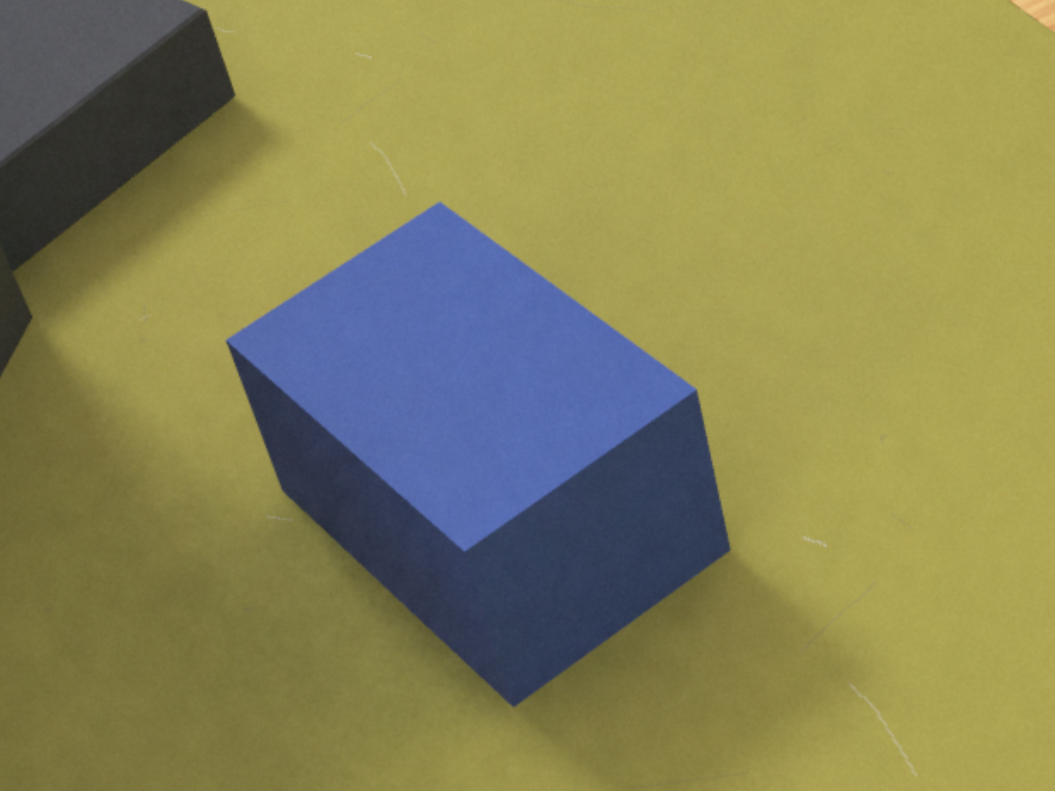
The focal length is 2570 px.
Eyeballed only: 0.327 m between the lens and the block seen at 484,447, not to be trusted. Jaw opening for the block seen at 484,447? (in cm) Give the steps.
Distance from the camera ≈ 44.9 cm
Opposite edges: (319, 280), (660, 601)
Apparent size = √((660 - 319)² + (601 - 280)²) = 468 px
Physical size = distance from the camera × apparent size / focal length = 44.9 × 468 / 2570 = 8.2 cm
